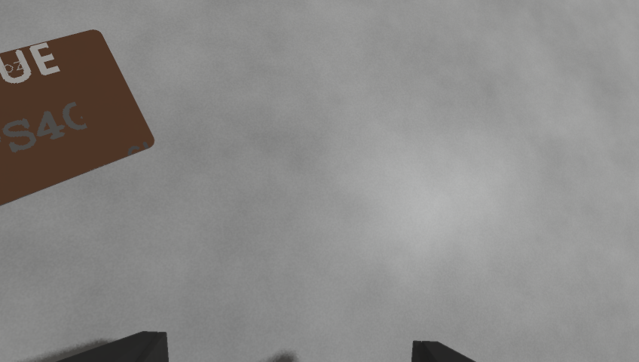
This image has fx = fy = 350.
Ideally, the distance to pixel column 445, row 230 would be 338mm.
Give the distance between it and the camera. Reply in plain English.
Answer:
The depth at pixel column 445, row 230 is 159mm.
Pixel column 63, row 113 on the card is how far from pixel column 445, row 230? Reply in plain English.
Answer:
From pixel column 63, row 113 on the card to pixel column 445, row 230 it is 162mm.
